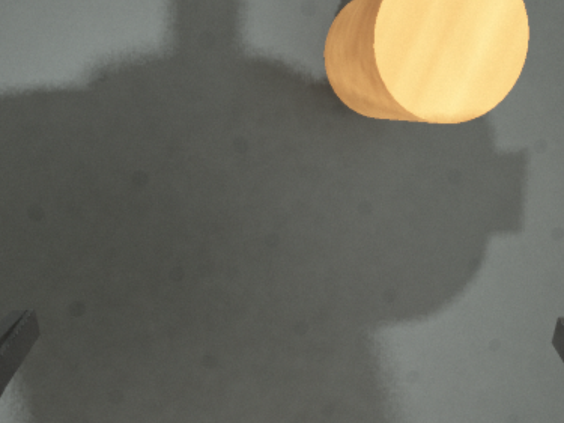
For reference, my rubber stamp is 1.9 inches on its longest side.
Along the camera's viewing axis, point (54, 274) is 5.3 inches out.
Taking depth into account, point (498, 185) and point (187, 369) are 3.6 inches apart.
